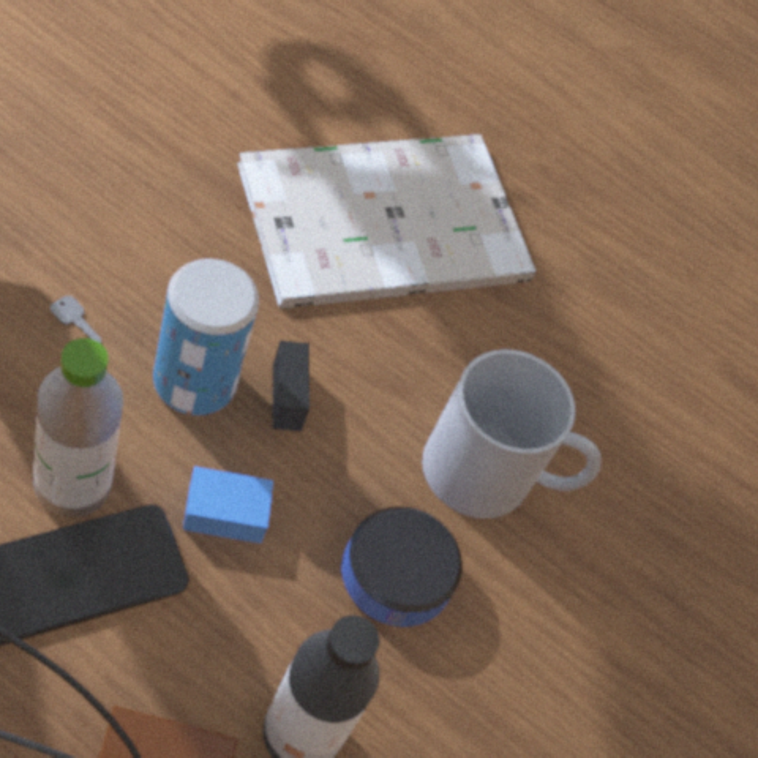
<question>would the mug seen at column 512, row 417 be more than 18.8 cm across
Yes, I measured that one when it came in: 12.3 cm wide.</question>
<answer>No</answer>
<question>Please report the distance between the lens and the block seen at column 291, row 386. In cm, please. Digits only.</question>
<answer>109.8</answer>
